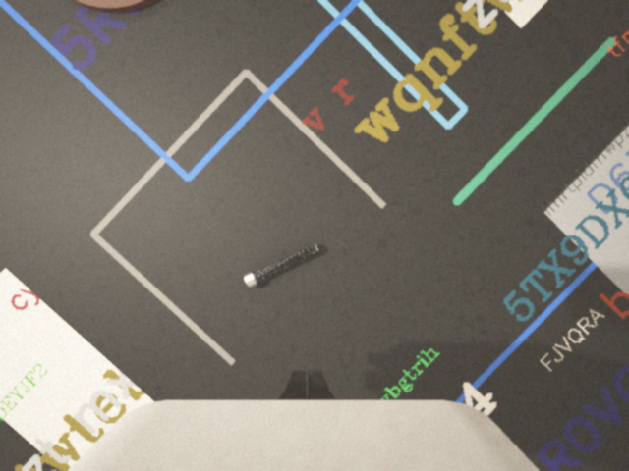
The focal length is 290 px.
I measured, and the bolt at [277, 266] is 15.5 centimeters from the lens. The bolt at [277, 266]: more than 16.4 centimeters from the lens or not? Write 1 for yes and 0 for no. 0
